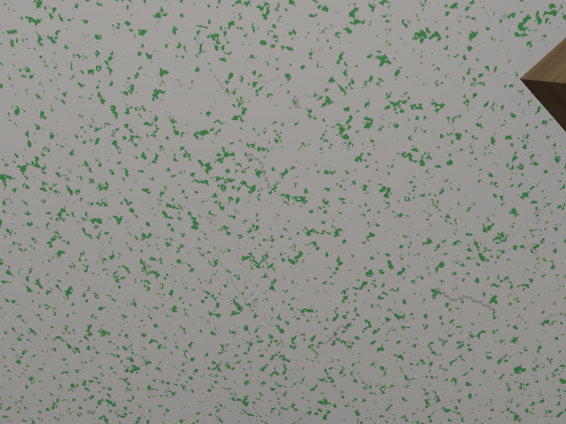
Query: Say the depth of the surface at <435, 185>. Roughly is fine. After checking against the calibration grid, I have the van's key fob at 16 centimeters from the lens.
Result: ~8 centimeters
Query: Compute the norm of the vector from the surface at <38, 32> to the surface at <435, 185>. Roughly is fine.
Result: ~8 centimeters
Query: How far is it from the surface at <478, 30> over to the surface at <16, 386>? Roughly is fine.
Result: ~13 centimeters
